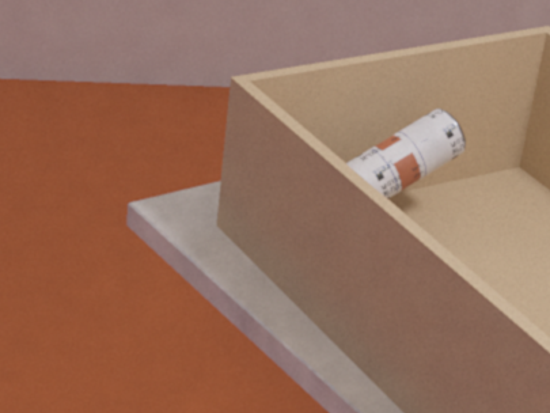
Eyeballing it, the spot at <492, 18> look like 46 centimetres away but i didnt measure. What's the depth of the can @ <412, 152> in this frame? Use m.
The can @ <412, 152> is at a depth of 1.73 m.

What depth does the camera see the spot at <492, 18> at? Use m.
The spot at <492, 18> sits 4.17 m from the camera.

